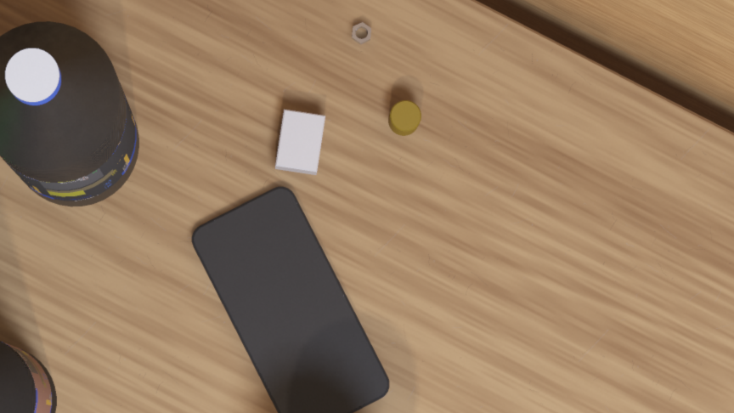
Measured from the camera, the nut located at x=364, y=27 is 1.68 m away.
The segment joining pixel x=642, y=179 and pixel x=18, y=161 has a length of 0.47 m.
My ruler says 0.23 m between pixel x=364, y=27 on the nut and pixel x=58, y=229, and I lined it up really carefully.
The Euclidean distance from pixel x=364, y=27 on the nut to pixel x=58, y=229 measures 0.23 m.
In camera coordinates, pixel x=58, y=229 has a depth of 1.52 m.
